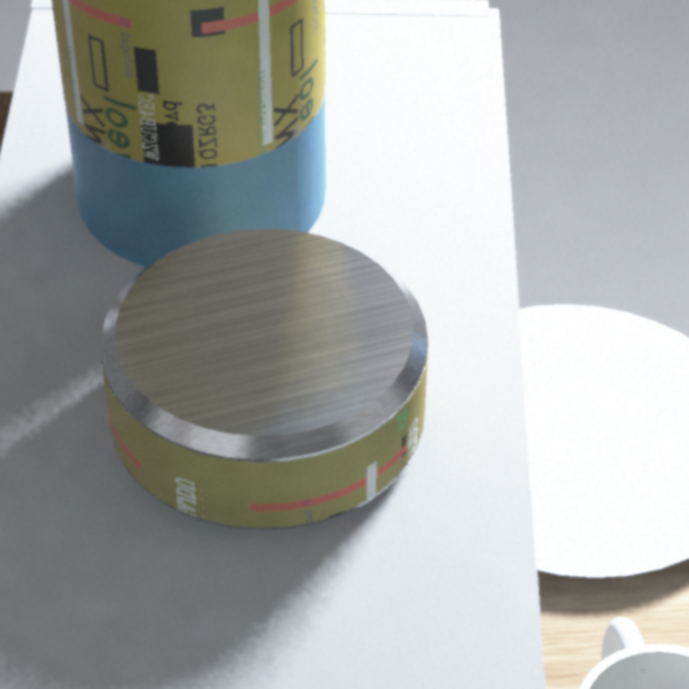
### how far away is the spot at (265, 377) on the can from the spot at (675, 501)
The distance is about 521 mm.

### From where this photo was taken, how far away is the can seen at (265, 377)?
Close to 475 mm.

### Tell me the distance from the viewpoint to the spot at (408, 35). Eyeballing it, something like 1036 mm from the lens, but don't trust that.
I'd say 640 mm.

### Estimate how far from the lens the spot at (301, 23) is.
It's 513 mm away.

